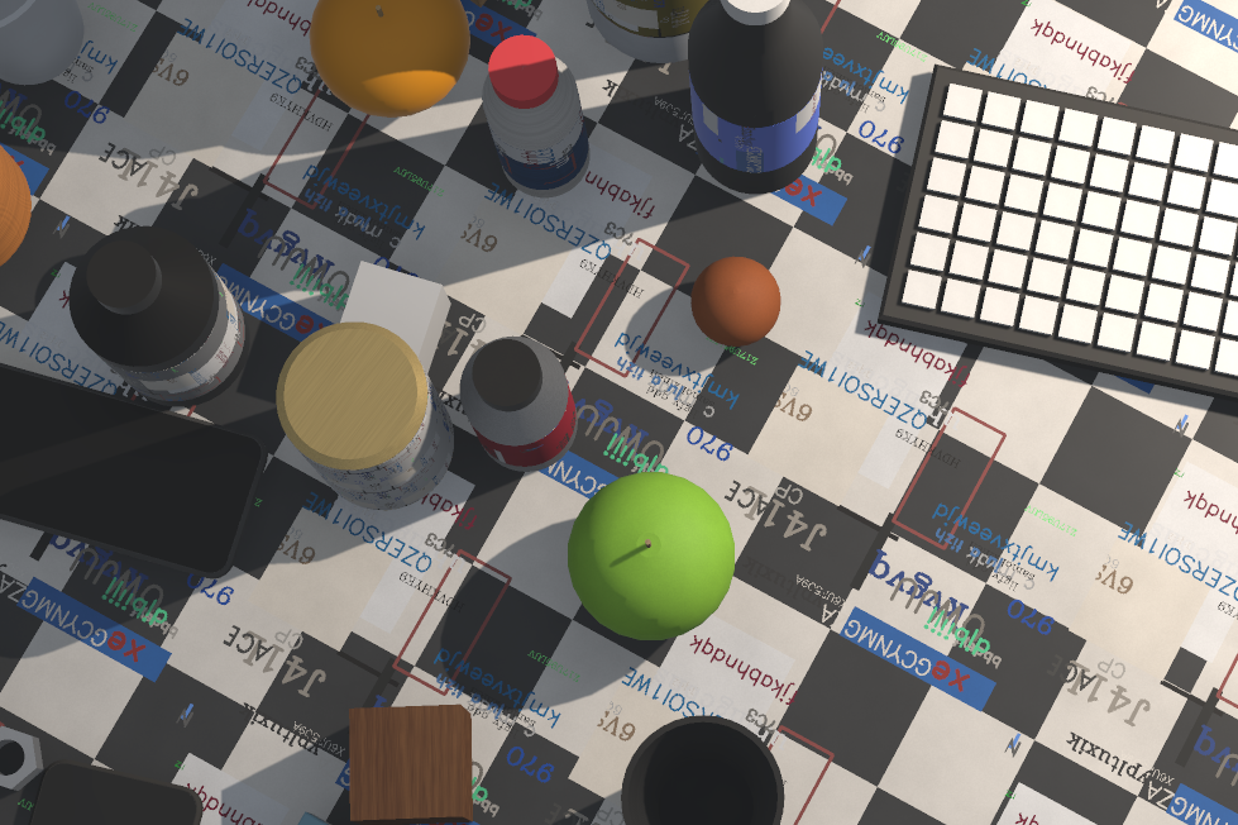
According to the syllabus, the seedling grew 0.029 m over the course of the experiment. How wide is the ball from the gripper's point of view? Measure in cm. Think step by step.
Distance ≈ 137.7 cm
Endpoints: (691, 301), (779, 301)
Apparent span = 779 − 691 = 88 px
Focal length ≈ 2930 px
True span = distance × apparent span ÷ focal length = 137.7 × 88 ÷ 2930 = 4.1 cm
